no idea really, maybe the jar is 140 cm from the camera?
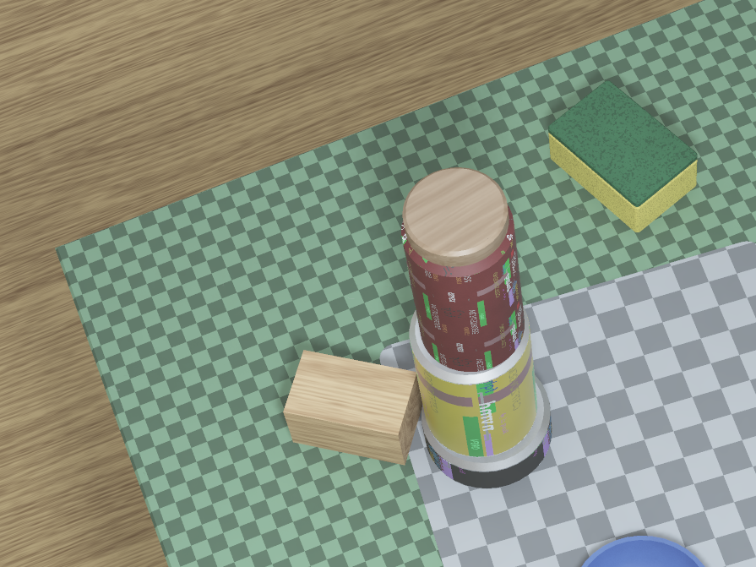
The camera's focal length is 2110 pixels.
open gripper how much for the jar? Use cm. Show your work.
Depth ~ 119.9 cm
Endpoints: (409, 279), (517, 259)
Span in pixels = sqrt((517 - 409)**2 + (279 - 259)**2) = 110 px
Physical span = depth * span in pixels / focal length = 119.9 * 110 / 2110 = 6.3 cm
